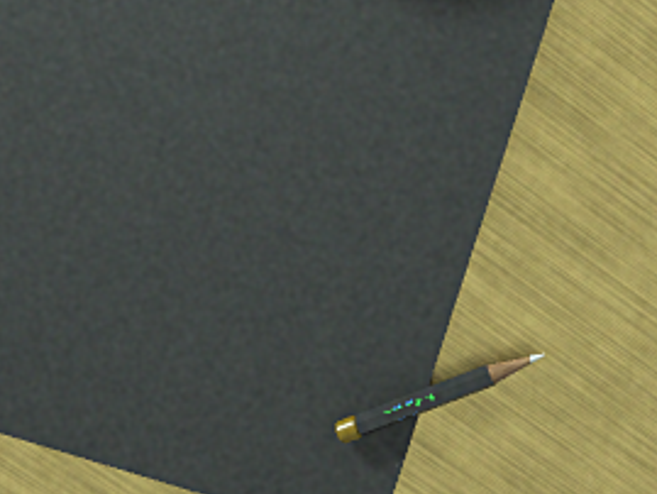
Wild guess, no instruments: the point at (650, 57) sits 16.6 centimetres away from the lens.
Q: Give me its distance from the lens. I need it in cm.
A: 37.6 centimetres
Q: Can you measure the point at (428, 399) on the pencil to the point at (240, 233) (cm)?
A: 10.4 centimetres
